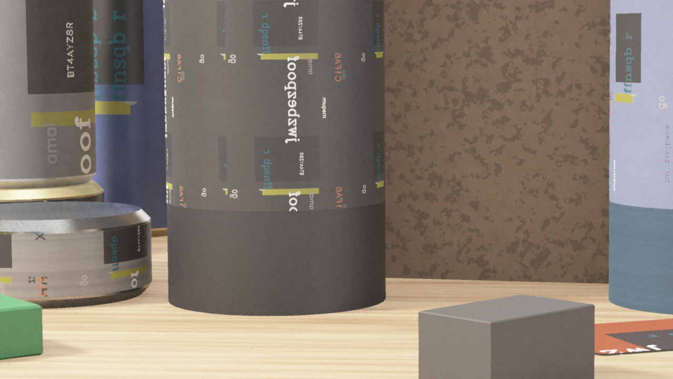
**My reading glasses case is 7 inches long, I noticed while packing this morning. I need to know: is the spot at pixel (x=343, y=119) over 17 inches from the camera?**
Yes.

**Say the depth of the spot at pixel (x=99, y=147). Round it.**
36 inches.

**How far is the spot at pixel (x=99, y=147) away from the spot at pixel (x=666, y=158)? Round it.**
14 inches.

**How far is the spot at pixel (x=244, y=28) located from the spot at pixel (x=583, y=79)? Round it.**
6 inches.

